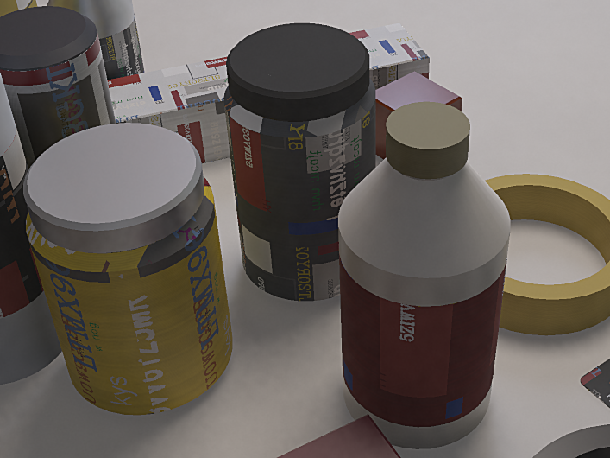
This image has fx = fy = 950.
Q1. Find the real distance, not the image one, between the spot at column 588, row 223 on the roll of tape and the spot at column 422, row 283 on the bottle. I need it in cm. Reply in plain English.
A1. Approximately 18.7 centimeters.

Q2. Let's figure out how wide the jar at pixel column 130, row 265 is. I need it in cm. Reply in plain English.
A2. roughly 7.3 centimeters

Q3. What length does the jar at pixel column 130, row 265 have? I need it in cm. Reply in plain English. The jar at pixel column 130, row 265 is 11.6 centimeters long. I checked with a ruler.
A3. Based on your figure, 11.6 centimeters.

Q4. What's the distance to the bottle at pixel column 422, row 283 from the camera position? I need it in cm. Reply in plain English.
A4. It's 31.7 centimeters away.

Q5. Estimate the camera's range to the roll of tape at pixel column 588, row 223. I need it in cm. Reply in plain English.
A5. 46.2 centimeters from the camera.

